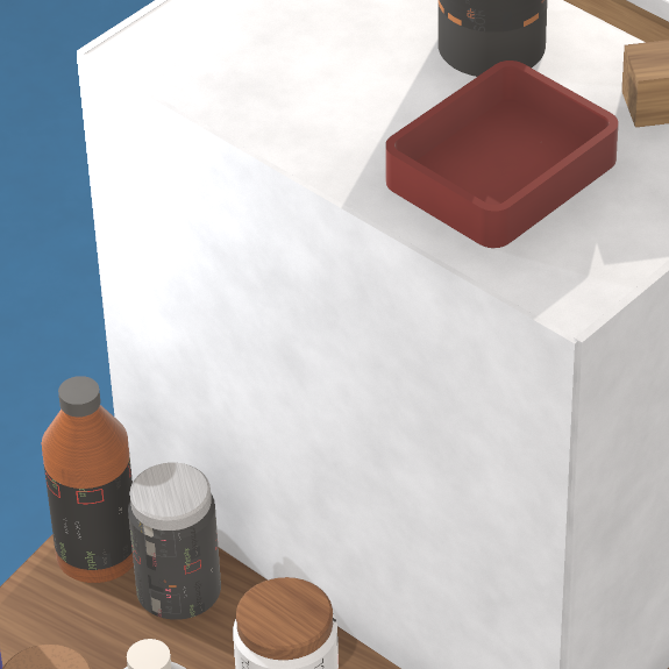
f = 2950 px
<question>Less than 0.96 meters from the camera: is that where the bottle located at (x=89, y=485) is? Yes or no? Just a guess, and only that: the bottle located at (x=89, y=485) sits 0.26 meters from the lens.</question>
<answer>no</answer>
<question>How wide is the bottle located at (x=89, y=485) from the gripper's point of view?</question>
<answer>Edge to edge, the bottle located at (x=89, y=485) spans 0.06 meters.</answer>
